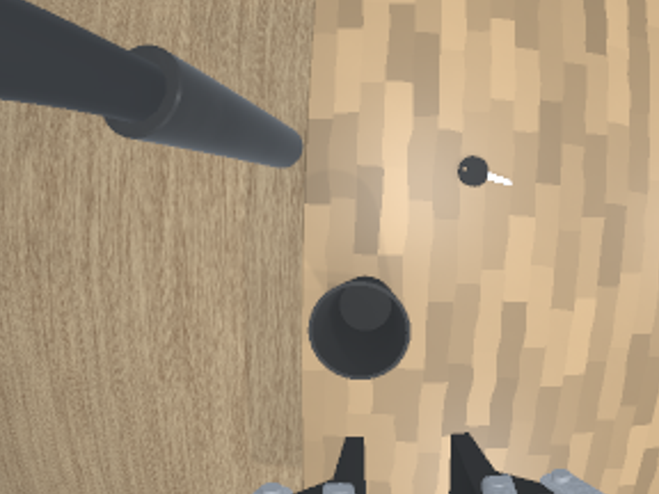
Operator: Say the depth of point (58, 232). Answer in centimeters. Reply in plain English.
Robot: Point (58, 232) is at a depth of 112.4 centimeters.
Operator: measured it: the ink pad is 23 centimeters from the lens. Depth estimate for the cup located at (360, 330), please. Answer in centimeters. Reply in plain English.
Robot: The camera depth at the cup located at (360, 330) is 43.3 centimeters.
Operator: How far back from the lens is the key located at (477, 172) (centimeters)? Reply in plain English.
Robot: The z-distance from the camera to the key located at (477, 172) is 40.6 centimeters.
